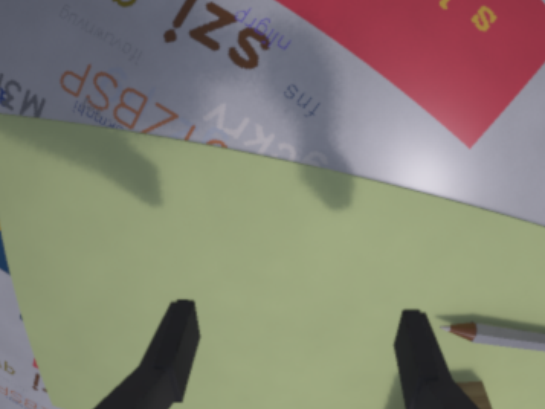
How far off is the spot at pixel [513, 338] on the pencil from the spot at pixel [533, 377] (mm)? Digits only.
63
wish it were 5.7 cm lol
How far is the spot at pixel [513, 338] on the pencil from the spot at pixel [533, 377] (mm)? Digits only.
63
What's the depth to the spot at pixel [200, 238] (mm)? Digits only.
166
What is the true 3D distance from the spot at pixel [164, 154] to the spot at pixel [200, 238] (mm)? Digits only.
38
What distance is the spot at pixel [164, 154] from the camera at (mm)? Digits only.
149
